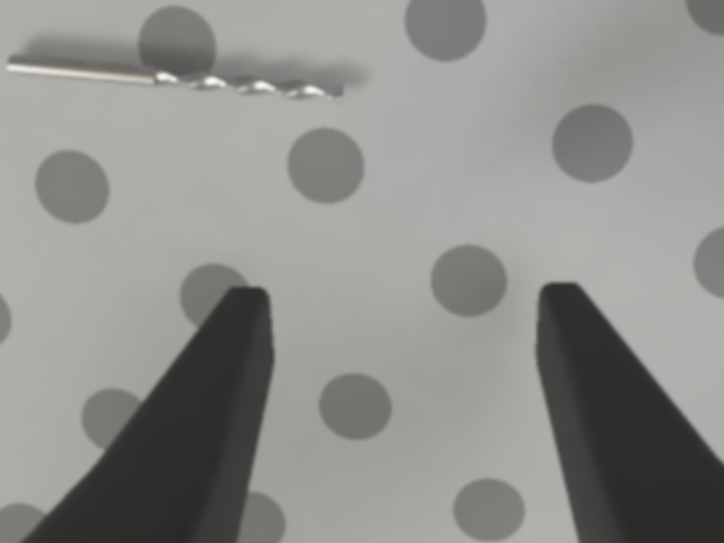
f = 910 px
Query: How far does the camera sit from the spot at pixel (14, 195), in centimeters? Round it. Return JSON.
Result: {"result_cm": 19}
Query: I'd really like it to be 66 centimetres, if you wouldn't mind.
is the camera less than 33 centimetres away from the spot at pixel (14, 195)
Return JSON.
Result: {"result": true}
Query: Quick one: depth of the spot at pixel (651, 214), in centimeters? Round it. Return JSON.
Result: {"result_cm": 17}
